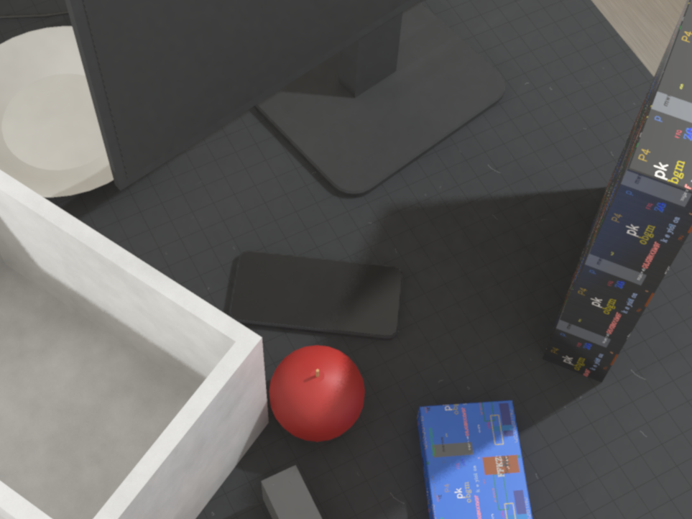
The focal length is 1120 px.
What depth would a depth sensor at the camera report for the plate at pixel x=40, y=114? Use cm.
The camera is 110.5 centimetres from the plate at pixel x=40, y=114.

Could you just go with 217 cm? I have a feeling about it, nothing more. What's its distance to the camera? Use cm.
Roughly 110.5 centimetres from the viewpoint.

